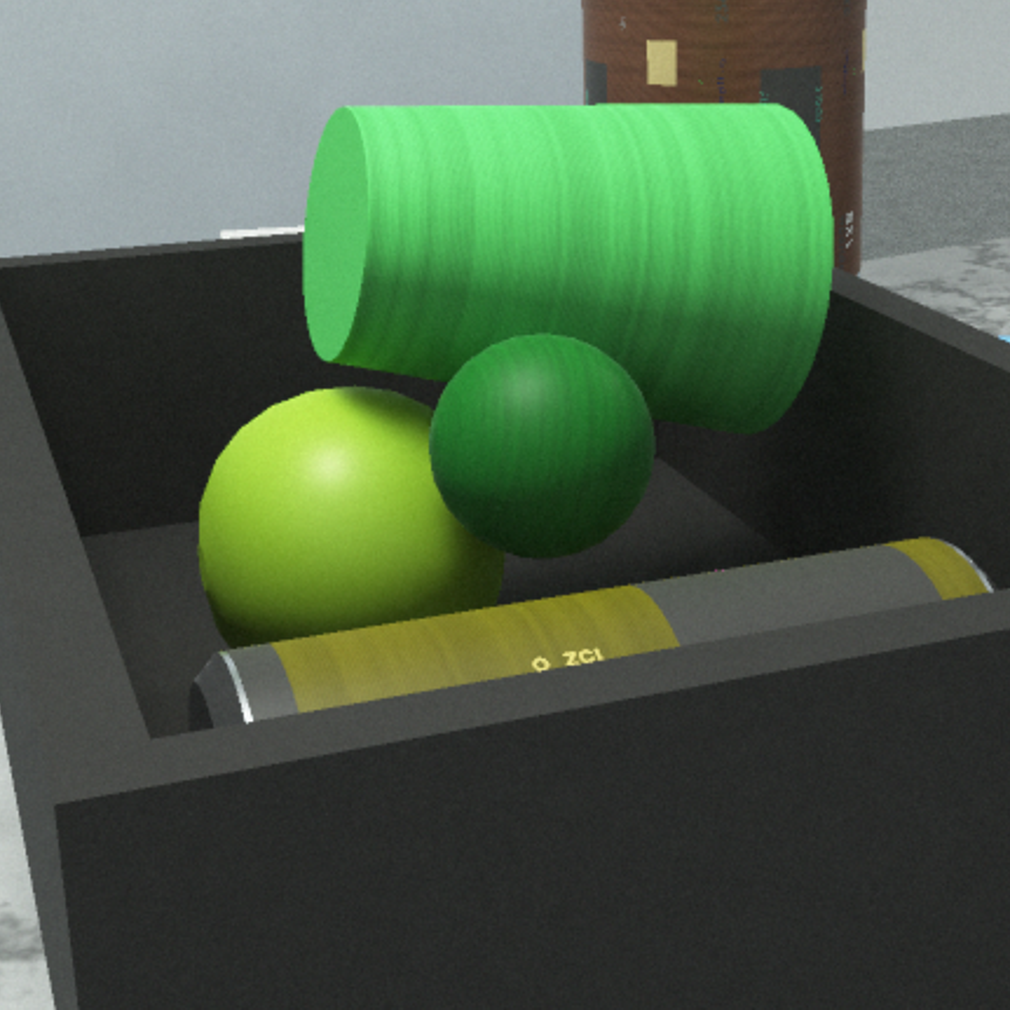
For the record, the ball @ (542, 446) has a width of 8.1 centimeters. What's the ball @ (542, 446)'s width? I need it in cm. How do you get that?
Actual span ≈ 8.1 cm (as stated)
There's nothing to calculate: the width is 8.1 cm.
